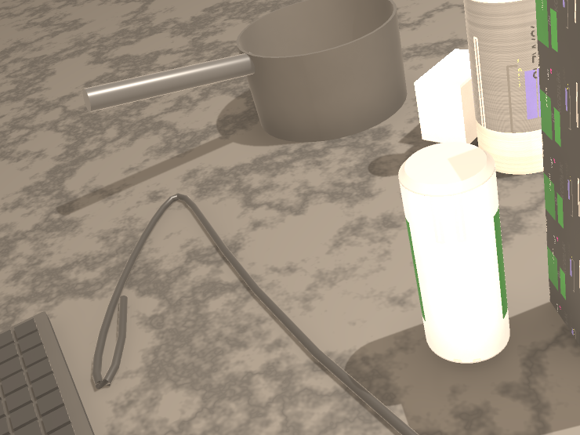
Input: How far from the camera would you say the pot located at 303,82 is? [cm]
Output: 71.7 cm.
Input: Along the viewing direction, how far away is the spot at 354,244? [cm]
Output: 59.5 cm.
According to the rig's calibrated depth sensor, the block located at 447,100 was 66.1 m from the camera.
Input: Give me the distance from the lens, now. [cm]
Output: 66.1 m can't be right. It looks like about 66.1 cm.
